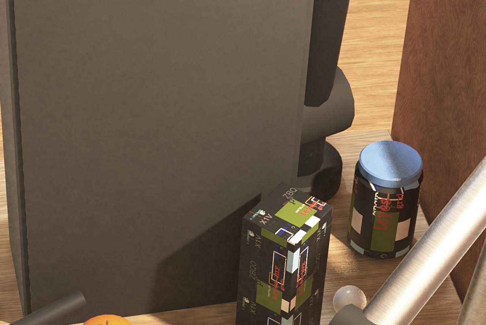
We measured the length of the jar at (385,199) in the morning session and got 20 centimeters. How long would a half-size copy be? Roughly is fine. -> 10 centimeters
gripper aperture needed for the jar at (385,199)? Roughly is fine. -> 11 centimeters
